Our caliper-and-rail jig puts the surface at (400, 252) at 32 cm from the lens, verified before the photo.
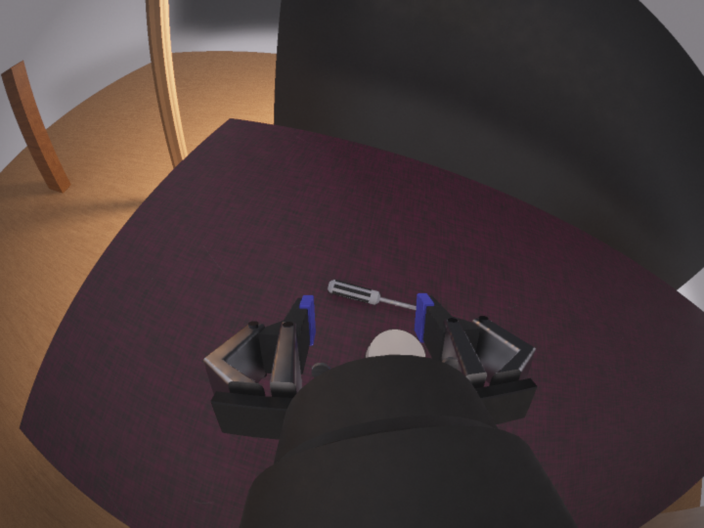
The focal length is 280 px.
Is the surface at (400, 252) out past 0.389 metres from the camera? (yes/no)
No
